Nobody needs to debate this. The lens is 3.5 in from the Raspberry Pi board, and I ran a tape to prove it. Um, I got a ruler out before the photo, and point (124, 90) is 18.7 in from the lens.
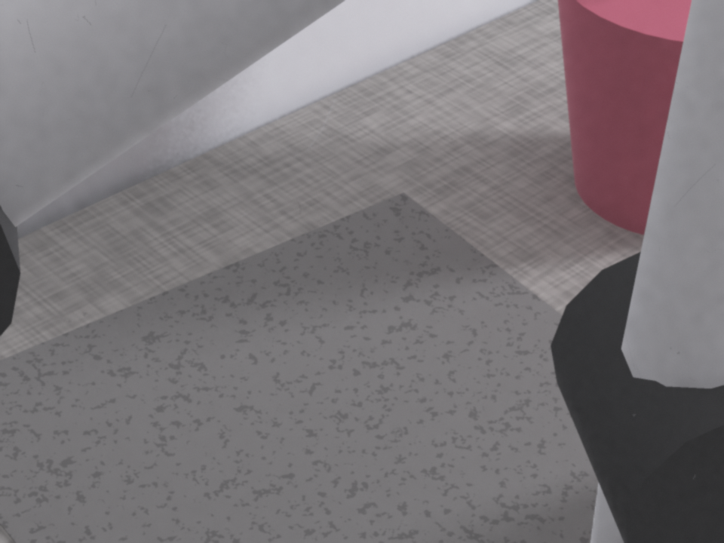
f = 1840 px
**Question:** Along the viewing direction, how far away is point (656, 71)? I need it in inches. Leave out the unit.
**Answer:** 35.3

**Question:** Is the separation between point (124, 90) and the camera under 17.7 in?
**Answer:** no

